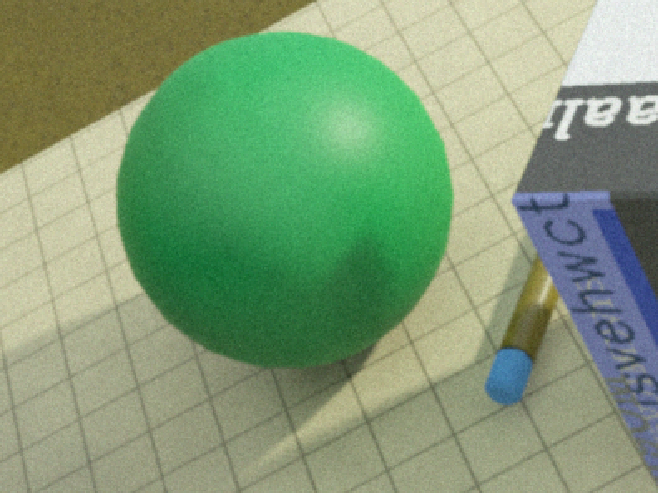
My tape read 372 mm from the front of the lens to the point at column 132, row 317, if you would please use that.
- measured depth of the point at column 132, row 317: 372 mm
